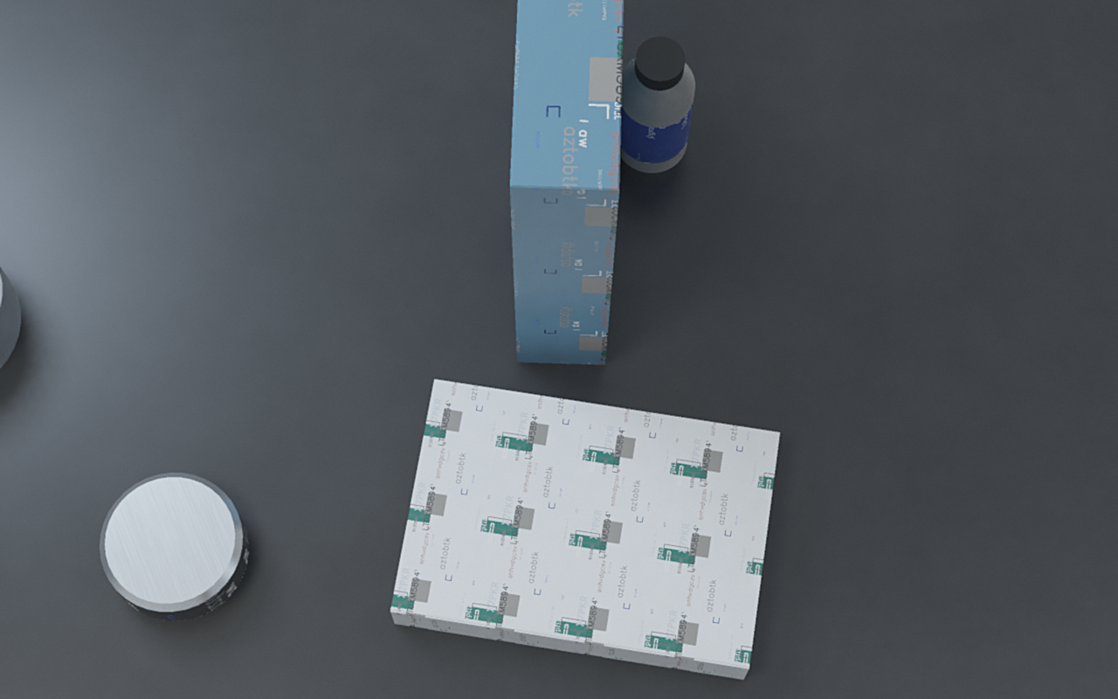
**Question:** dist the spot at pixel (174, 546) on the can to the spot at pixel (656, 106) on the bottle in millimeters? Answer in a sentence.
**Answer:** From the spot at pixel (174, 546) on the can to the spot at pixel (656, 106) on the bottle it is 393 millimetres.

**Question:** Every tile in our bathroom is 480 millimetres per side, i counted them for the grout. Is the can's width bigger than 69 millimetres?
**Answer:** Yes.

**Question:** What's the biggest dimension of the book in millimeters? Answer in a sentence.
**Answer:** The span of the book along its longest direction is 211 millimetres.

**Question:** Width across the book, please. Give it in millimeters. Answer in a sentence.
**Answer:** Width-wise, the book comes in at 149 millimetres.

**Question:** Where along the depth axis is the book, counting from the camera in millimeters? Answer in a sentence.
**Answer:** Seen from the camera, the book lies at a depth of 1227 millimetres.

